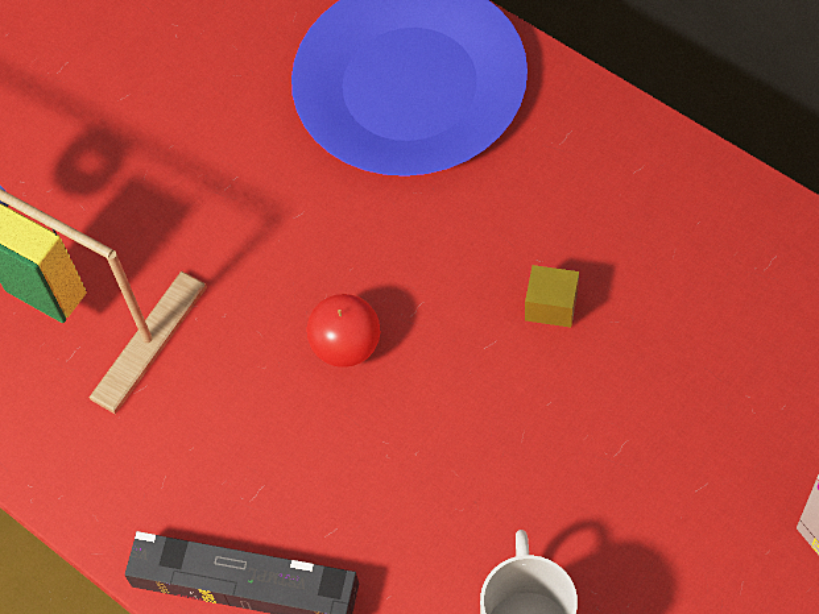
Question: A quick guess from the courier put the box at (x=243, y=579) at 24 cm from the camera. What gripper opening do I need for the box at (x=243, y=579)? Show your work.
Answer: Depth ≈ 161.4 cm
Opposite edges: (236, 606), (246, 553)
Size in the image = √((246 - 236)² + (606 - 553)²) = 54 px
Focal length ≈ 1780 px
Actual size = depth · size in the image / focal length = 161.4 · 54 / 1780 = 4.9 cm
